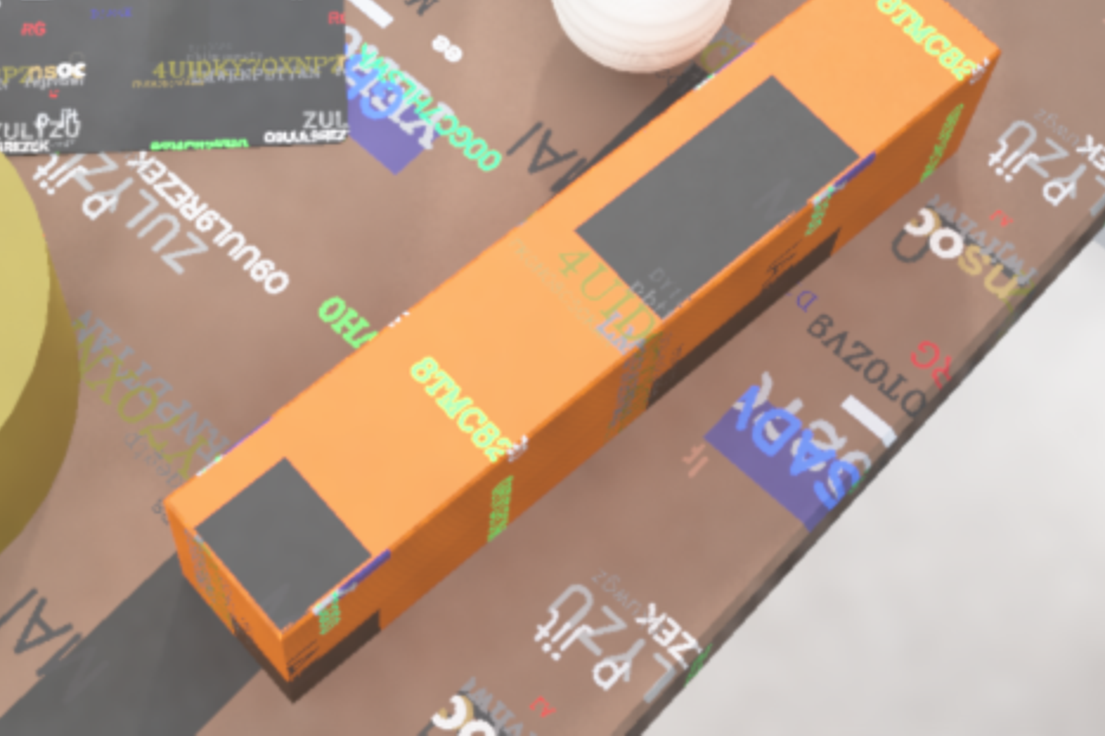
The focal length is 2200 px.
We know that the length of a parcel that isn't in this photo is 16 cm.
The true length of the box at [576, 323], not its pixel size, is 20.6 cm.
